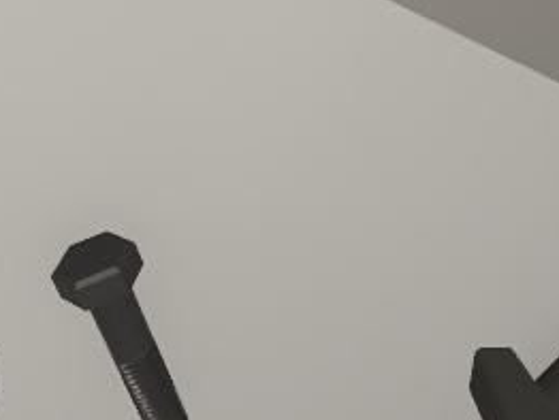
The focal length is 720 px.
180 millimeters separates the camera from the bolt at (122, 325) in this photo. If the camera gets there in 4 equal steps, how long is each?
45 millimeters

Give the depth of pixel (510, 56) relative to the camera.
201 millimeters

